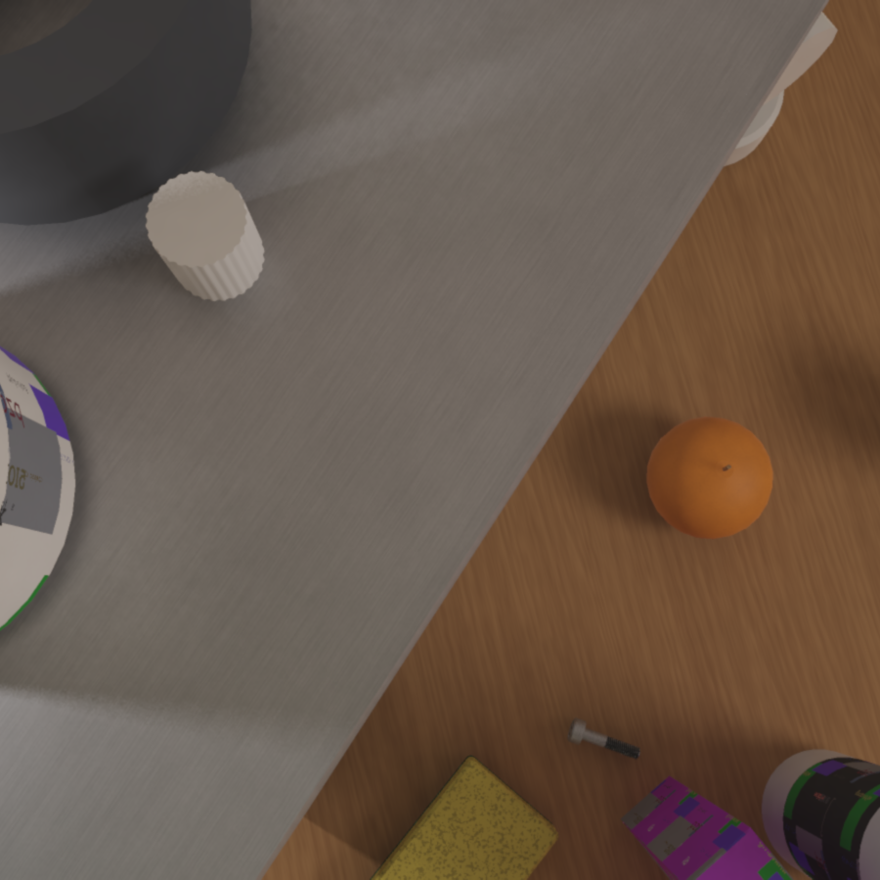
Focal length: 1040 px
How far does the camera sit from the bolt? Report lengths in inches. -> about 25.3 inches
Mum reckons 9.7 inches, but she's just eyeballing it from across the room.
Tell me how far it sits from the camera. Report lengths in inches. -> about 25.3 inches
